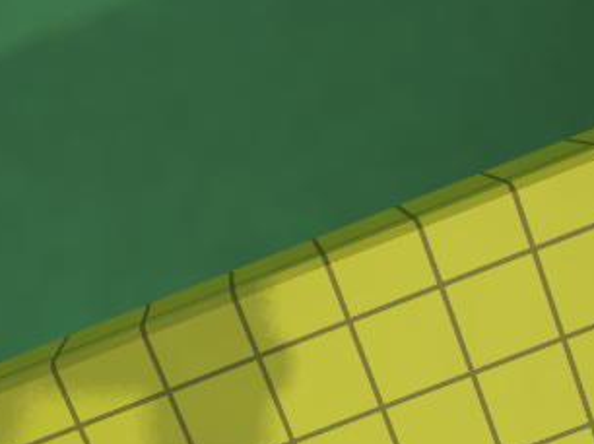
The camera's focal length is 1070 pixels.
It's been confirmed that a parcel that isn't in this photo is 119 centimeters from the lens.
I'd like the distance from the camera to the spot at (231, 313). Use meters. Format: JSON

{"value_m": 0.238}

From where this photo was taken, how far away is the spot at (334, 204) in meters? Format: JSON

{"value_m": 1.023}

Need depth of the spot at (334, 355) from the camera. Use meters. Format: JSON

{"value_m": 0.241}

